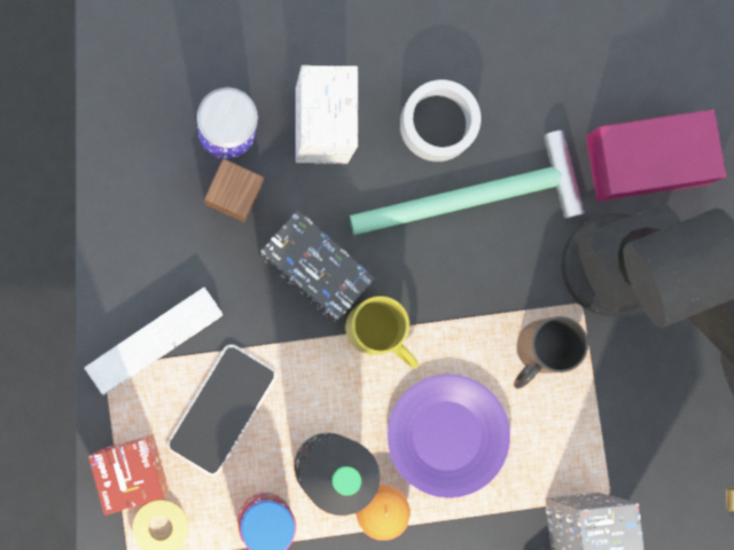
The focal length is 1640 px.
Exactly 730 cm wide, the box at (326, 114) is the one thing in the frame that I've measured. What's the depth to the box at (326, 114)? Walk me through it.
730 cm can't be right, so I'll go by the picture.
Actual size: about 7.2 cm
Edges: (296, 114), (356, 114)
Size in pixels = 356 - 296 = 60 px
Depth = focal length * actual size / size in pixels = 1640 * 7.2 / 60 = 196.8 cm
